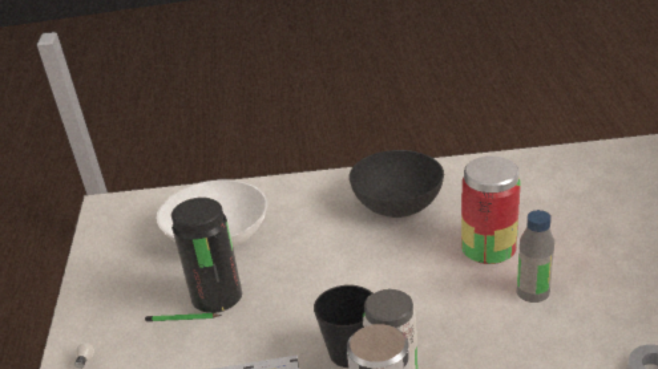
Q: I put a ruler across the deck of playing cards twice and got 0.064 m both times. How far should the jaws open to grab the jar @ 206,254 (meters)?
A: 0.066
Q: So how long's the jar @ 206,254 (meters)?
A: 0.154
